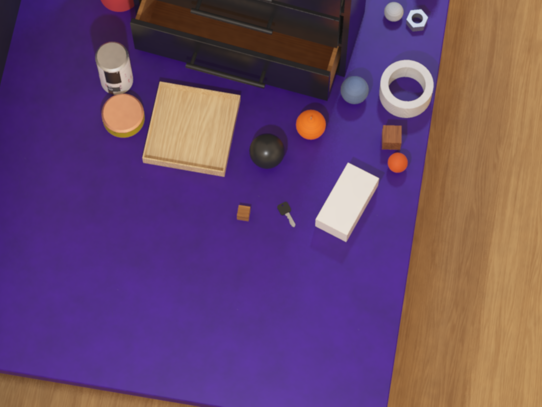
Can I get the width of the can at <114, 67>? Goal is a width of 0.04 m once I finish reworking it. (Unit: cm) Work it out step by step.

Depth ≈ 341.4 cm
Edges: (98, 71), (130, 64)
Size in pixels = √((130 − 98)² + (71 − 64)²) = 33 px
Focal length ≈ 1720 px
True size = depth × size in pixels / focal length = 341.4 × 33 / 1720 = 6.6 cm
